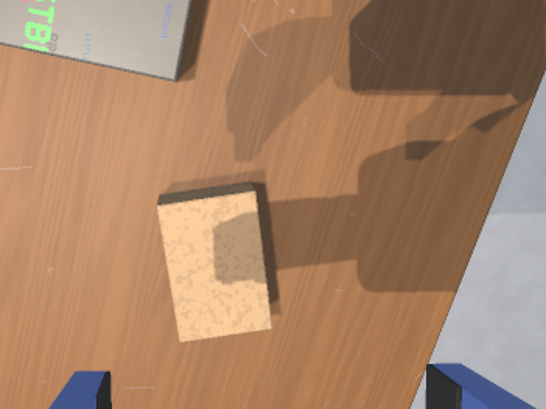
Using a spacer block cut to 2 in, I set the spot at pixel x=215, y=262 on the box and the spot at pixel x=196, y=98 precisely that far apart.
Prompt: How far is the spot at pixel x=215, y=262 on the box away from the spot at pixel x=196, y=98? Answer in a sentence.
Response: It comes to 2 in.

